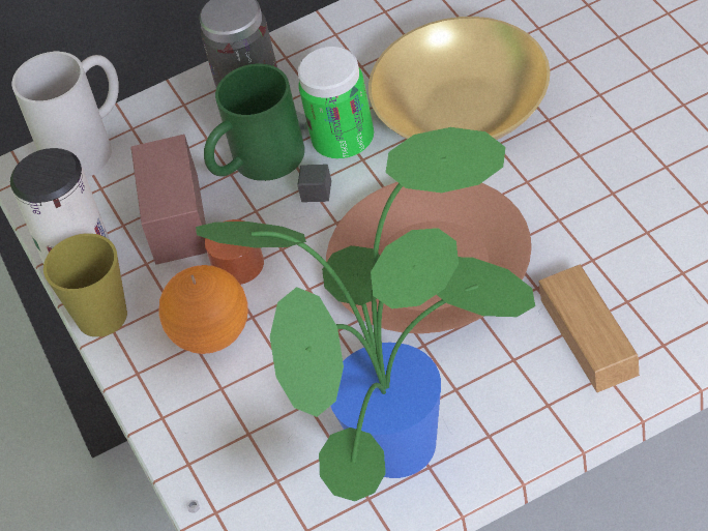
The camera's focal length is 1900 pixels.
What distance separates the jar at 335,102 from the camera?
Approx. 1.77 metres

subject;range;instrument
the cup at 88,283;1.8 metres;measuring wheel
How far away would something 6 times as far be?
10.8 metres

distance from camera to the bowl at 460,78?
Approx. 1.93 metres

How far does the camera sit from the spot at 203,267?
Approx. 1.73 metres

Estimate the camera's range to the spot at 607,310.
Approx. 1.68 metres

